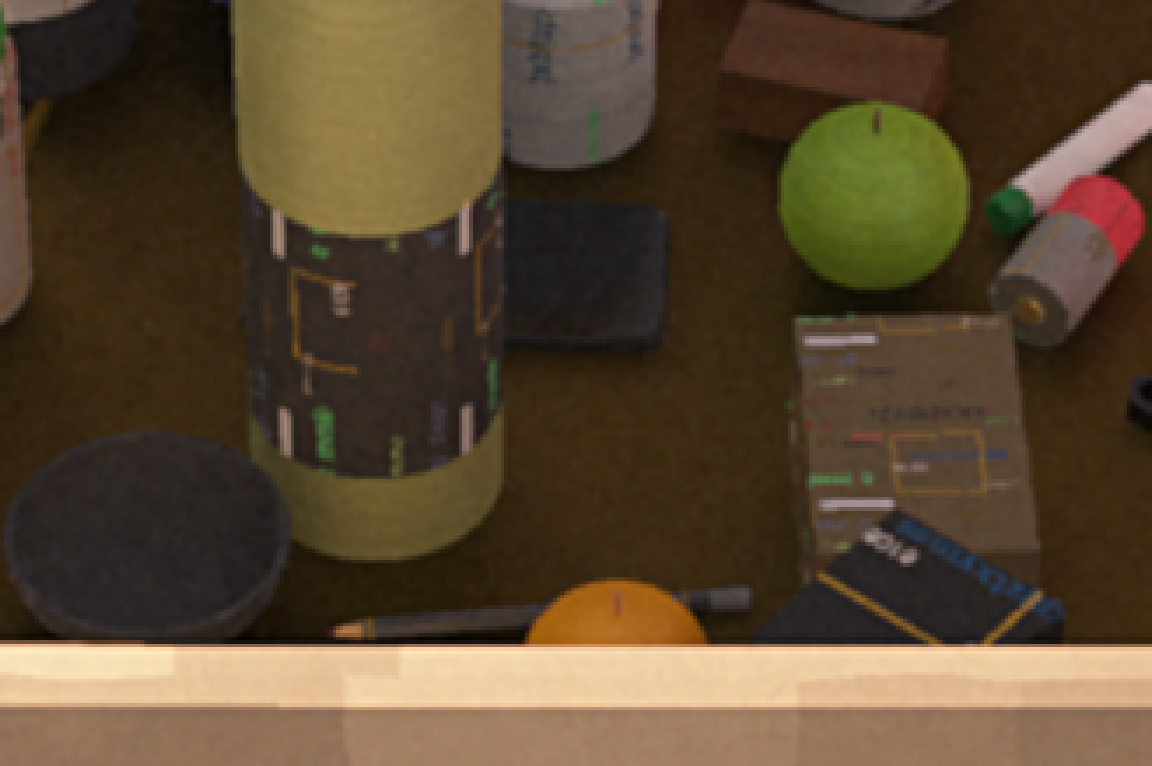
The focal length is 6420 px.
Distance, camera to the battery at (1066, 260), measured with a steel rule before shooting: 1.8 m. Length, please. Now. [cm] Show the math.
Depth = 180.0 cm, as given
Opposite edges: (1012, 333), (1121, 187)
Apparent span = sqrt((1121 - 1012)^2 + (333 - 187)^2) = 182 px
True span = depth * apparent span / focal length = 180.0 * 182 / 6420 = 5.1 cm
